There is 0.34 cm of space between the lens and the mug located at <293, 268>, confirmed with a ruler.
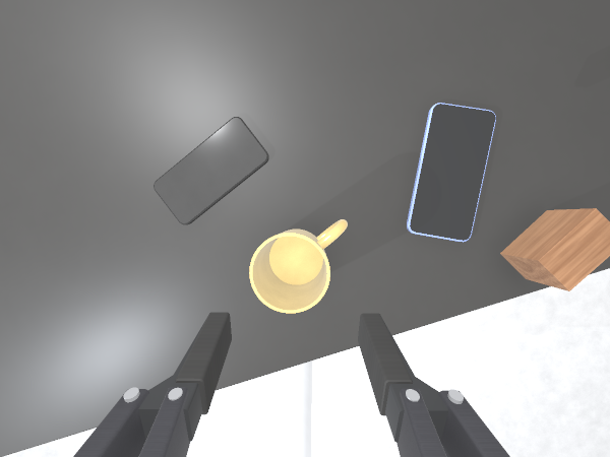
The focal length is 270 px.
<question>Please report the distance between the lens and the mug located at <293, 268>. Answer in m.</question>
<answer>0.34 cm can't be right. It looks like about 0.339 m.</answer>
